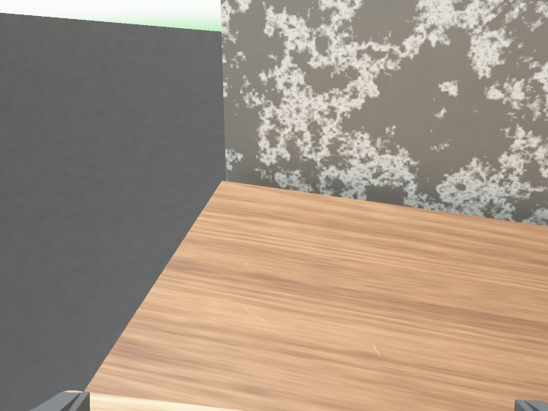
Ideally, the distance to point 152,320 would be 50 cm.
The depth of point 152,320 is 42.7 cm.
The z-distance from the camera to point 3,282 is 181.6 cm.
